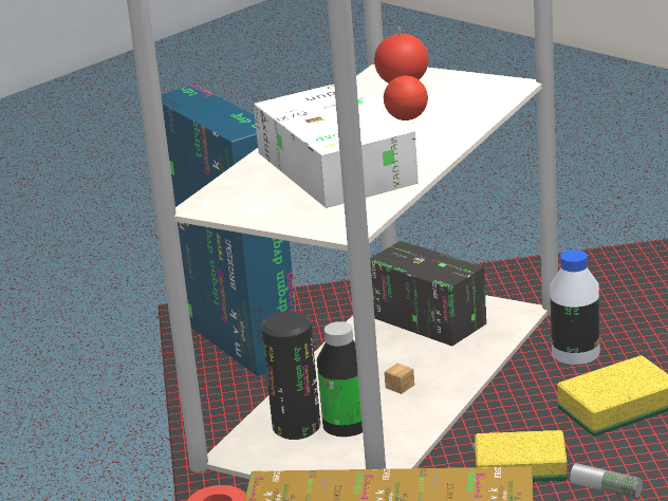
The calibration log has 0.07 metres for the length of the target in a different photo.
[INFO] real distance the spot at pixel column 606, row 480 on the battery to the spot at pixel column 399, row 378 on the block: 0.29 metres.
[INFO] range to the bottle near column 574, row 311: 1.95 metres.
